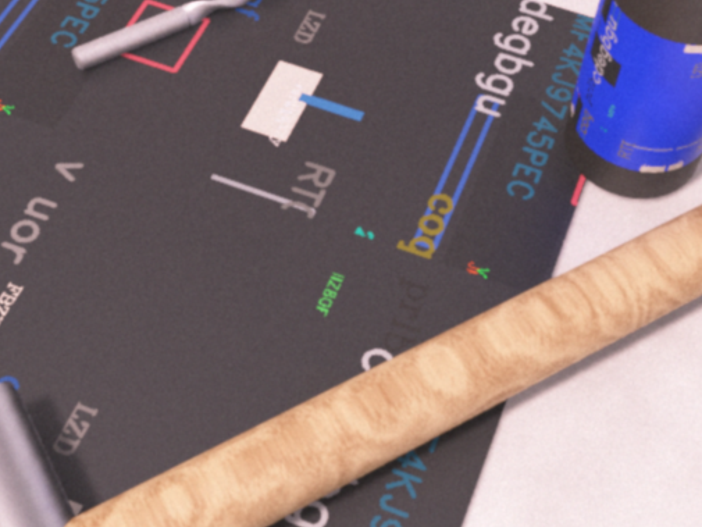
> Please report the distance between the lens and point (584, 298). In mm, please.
332 mm
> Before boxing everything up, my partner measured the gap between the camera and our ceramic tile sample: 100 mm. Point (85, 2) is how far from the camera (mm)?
425 mm
